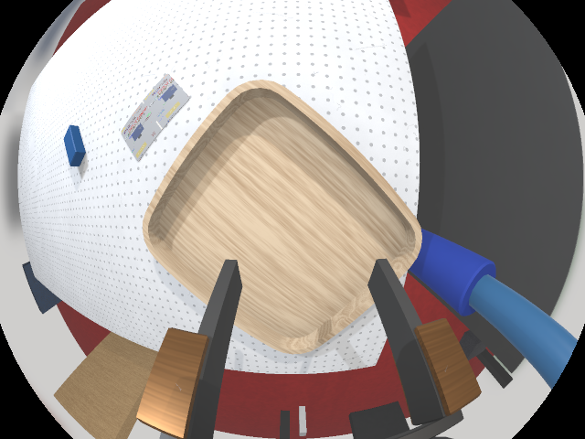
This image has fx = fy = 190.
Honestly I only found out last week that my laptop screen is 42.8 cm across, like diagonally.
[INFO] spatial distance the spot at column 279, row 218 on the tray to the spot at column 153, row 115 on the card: 16.9 cm
